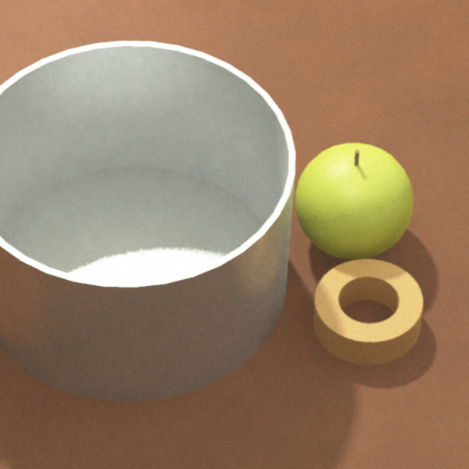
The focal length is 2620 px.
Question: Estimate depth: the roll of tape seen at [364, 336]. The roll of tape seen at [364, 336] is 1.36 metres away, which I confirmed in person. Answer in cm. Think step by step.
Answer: Distance from the camera = 136.0 cm (as stated)
So the depth is 136.0 cm.
